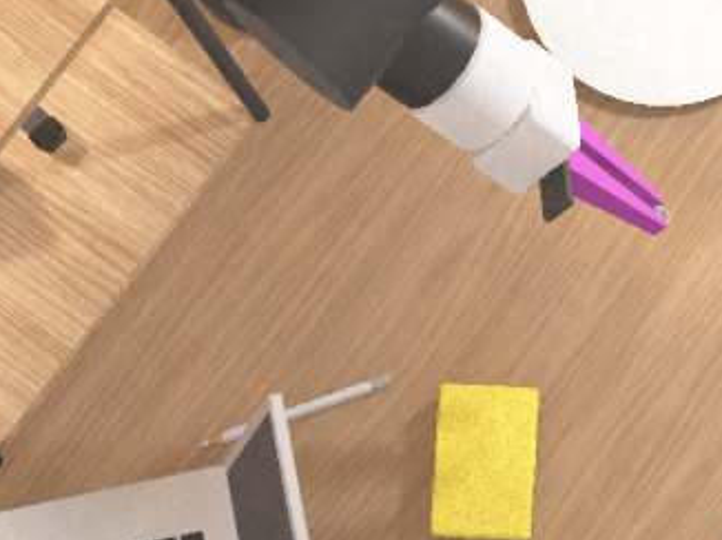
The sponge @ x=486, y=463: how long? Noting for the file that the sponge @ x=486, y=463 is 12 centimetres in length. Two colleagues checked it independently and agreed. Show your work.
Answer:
Physical size ~ 12.0 cm (as stated)
So the length is 12.0 cm.
